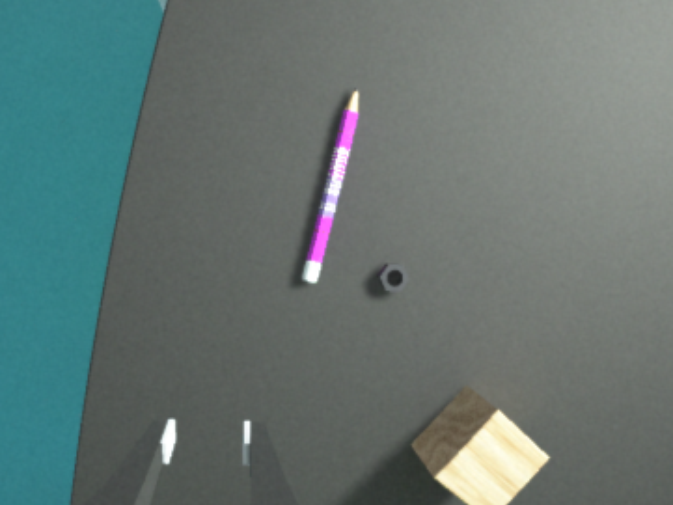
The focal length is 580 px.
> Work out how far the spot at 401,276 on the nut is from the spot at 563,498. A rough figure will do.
0.22 meters.
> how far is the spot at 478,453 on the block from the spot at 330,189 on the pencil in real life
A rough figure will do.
0.18 meters.
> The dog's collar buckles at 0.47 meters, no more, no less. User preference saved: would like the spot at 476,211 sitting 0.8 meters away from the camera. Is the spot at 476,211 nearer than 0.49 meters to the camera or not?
Yes.
